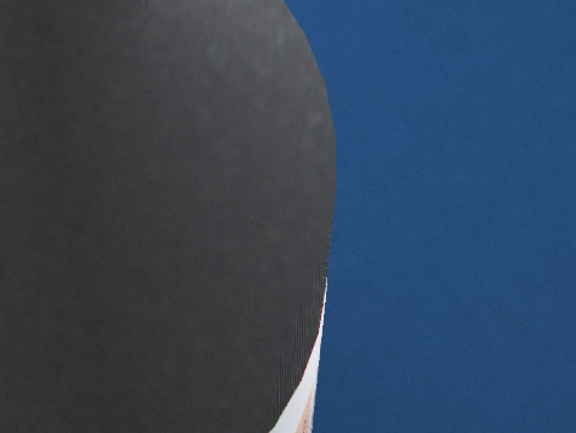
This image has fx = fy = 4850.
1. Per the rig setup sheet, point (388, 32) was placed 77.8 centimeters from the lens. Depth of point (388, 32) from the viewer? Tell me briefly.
That's 77.8 centimeters.
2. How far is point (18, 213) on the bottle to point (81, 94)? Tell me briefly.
Straight line: 2 centimeters.
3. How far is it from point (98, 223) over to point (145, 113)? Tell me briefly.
It comes to 1.4 centimeters.
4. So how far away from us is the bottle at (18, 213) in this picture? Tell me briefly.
The camera is 52.7 centimeters from the bottle at (18, 213).
